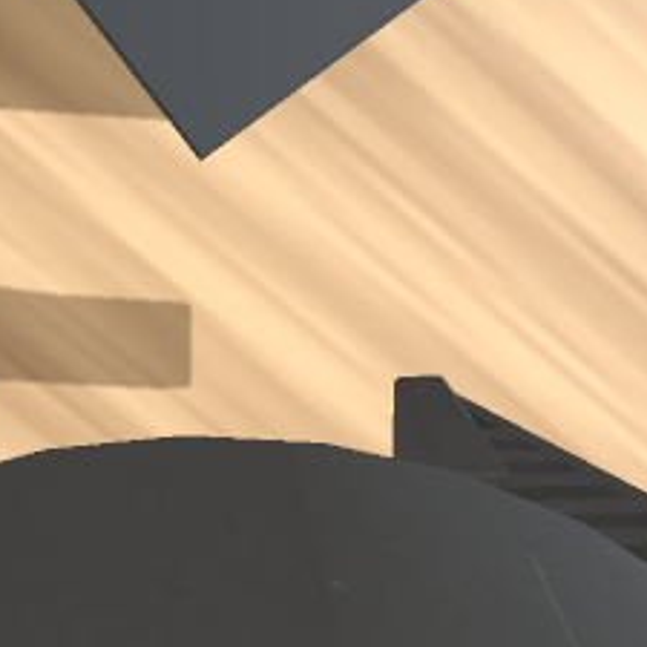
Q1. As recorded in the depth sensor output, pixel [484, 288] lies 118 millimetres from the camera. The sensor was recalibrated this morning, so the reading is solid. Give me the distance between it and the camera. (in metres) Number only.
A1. 0.118

